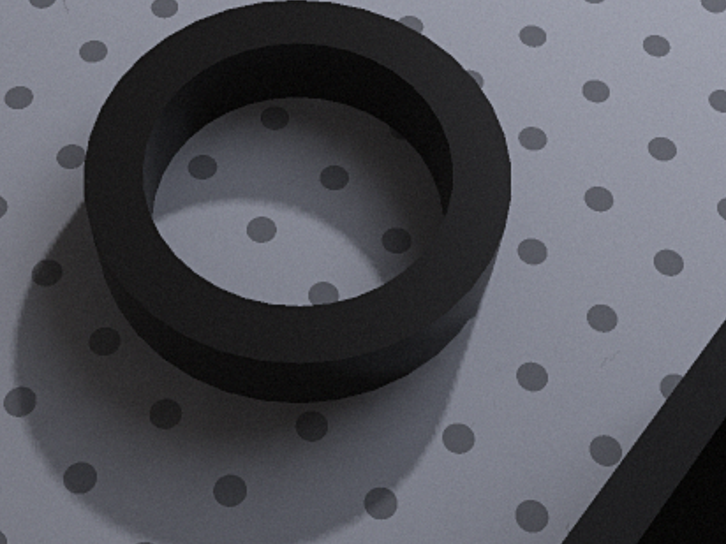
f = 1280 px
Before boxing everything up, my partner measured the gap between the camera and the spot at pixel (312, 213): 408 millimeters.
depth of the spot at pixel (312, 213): 408 millimeters.
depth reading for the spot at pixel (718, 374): 288 millimeters.
